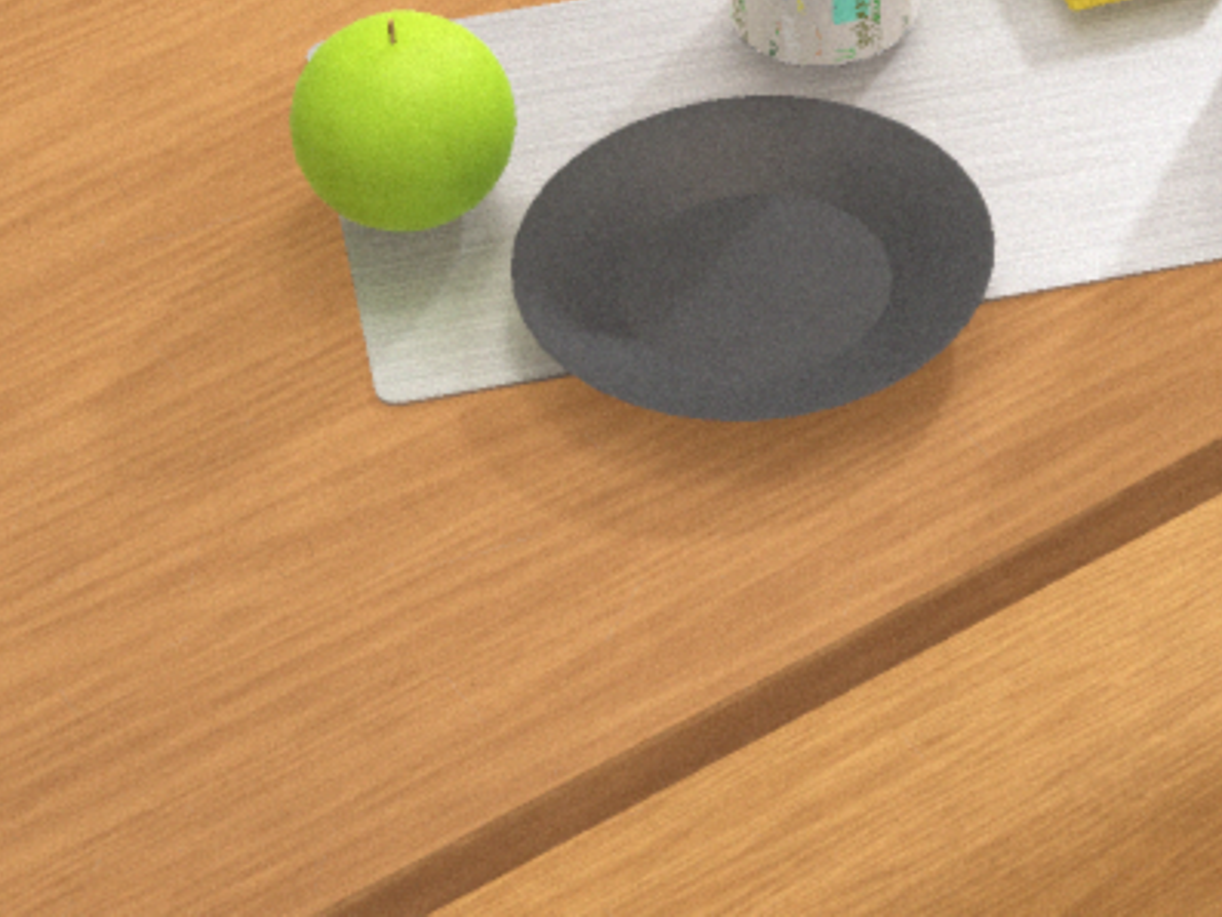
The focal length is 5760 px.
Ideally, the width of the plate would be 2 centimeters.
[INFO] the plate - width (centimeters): 18
